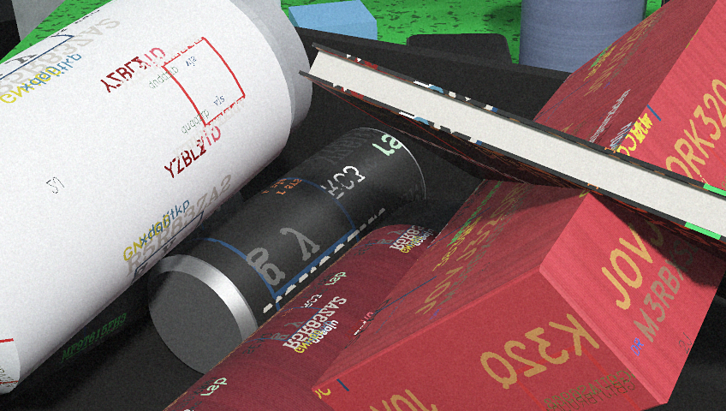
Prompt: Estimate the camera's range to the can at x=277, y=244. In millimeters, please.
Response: The camera is 347 mm from the can at x=277, y=244.

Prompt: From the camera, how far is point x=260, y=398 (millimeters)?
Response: 242 mm.

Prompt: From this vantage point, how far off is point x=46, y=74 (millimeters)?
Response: I'd say 269 mm.

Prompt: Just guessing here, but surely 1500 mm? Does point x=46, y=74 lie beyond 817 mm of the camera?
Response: No

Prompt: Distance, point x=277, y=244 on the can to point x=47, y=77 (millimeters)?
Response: I get 111 mm.

